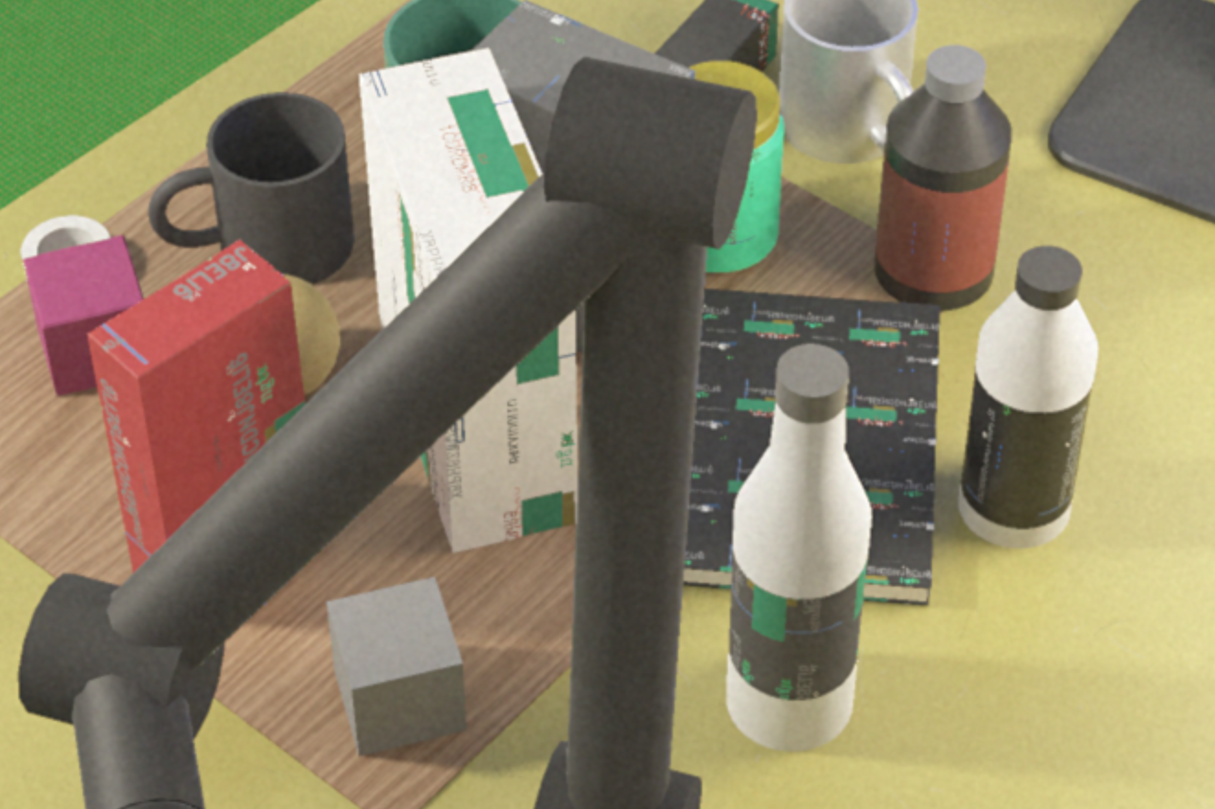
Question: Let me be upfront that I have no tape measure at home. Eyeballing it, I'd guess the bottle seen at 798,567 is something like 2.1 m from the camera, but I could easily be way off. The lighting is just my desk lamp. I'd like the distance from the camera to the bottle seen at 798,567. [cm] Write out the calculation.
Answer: Physical size ≈ 5.8 cm
Edge pixels: (734, 541), (866, 553)
Size in the image = √((866 - 734)² + (553 - 541)²) = 133 px
Focal length ≈ 2870 px
Distance = focal length × physical size / size in the image = 2870 × 5.8 / 133 = 125.2 cm
